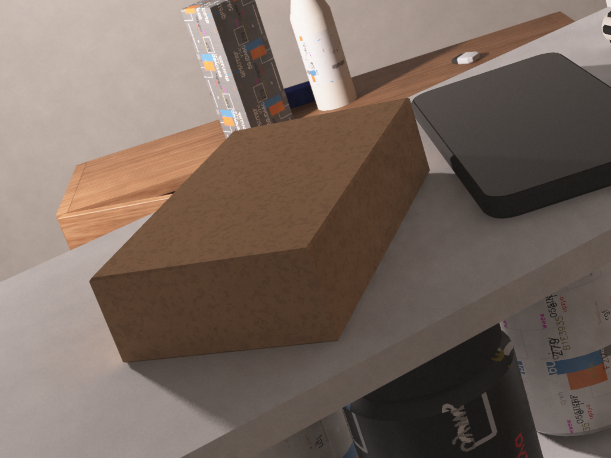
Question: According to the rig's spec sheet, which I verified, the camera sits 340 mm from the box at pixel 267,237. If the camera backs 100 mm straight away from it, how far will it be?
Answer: 440 mm

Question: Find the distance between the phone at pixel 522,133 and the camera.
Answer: 423 mm

